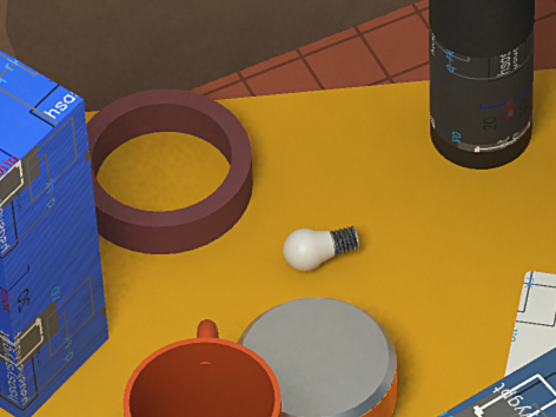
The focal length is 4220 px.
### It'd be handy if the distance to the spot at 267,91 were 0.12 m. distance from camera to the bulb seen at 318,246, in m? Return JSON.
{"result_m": 2.25}

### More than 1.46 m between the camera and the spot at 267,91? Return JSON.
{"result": true}

